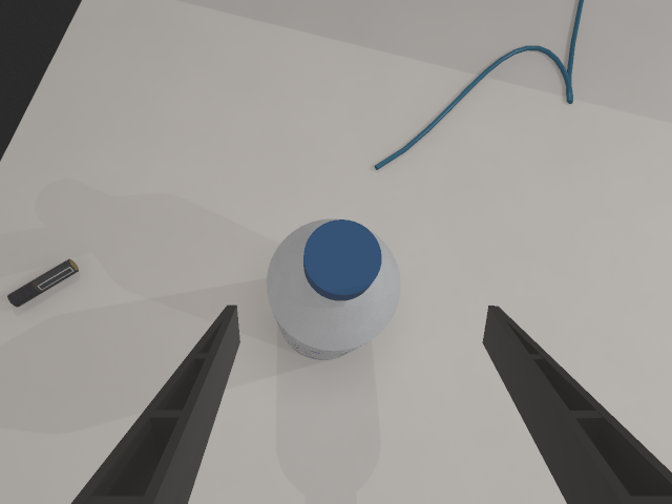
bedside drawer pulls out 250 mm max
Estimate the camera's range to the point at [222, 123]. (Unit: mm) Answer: Estimated at 352 mm.
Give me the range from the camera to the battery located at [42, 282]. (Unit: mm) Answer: Approximately 297 mm.
